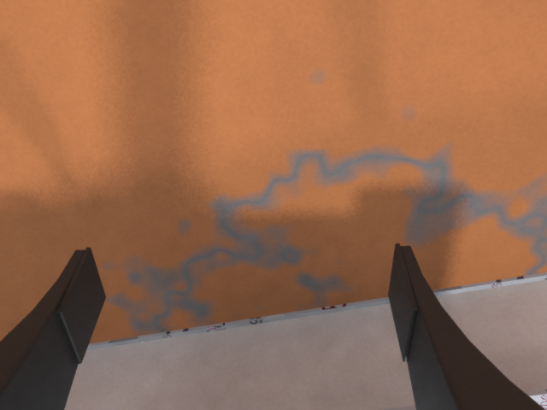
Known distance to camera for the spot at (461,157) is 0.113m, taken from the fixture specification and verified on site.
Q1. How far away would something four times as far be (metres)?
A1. 0.452m

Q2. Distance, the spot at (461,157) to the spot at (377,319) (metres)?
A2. approx. 0.048m

